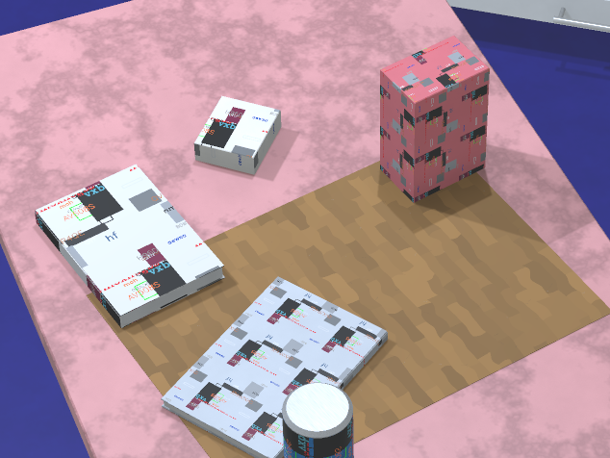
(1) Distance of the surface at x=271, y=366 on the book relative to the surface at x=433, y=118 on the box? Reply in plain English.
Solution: Straight-line distance, the surface at x=433, y=118 on the box to the surface at x=271, y=366 on the book: 0.32m.
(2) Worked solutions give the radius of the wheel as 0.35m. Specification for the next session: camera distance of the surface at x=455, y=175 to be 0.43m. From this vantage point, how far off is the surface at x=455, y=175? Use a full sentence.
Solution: The camera sees the surface at x=455, y=175 at a depth of 2.48m.
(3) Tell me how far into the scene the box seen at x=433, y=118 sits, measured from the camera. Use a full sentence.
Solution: In camera coordinates, the box seen at x=433, y=118 has a depth of 2.4m.
